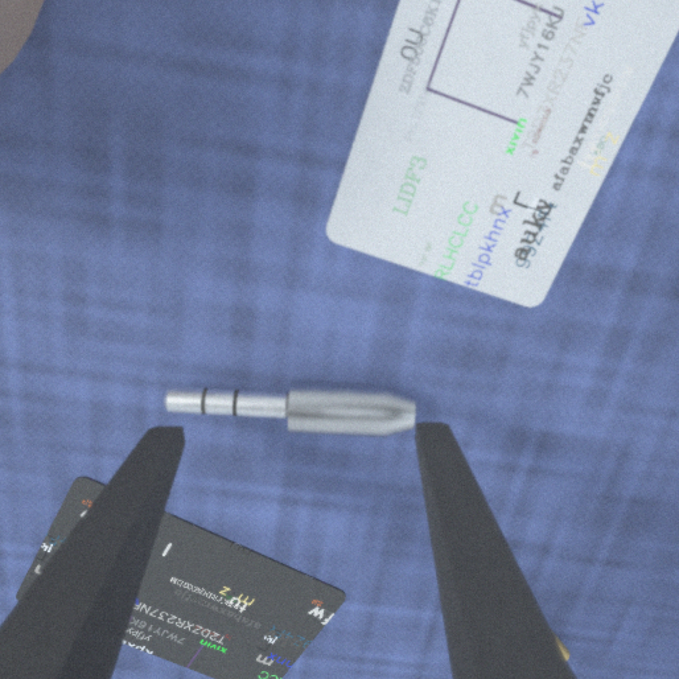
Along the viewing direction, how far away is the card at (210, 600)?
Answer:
17.6 centimeters
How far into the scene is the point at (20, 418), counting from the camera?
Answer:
15.2 centimeters
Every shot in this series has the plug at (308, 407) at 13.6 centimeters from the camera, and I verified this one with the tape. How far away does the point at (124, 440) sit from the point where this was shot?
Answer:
15.4 centimeters
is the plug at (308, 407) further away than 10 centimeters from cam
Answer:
yes
